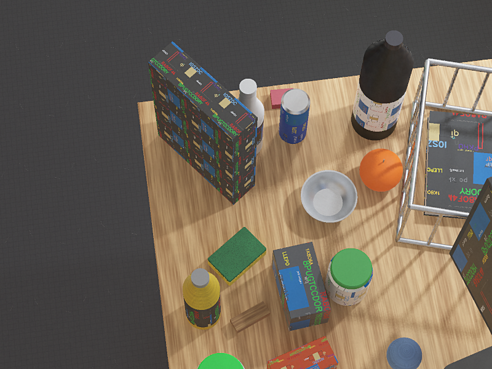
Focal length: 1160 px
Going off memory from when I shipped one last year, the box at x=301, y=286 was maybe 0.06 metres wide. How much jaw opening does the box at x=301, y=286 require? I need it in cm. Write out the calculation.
Depth ≈ 203.2 cm
Endpoints: (278, 291), (322, 280)
Size in the image = √((322 − 278)² + (291 − 280)²) = 45 px
Physical size = depth × size in the image / focal length = 203.2 × 45 / 1160 = 7.9 cm
